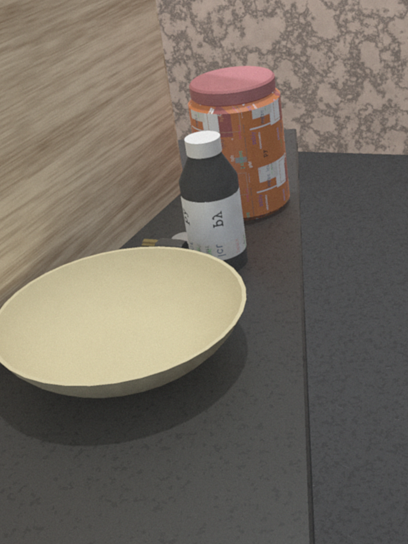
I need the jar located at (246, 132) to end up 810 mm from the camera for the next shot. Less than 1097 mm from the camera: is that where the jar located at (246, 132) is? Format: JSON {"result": true}
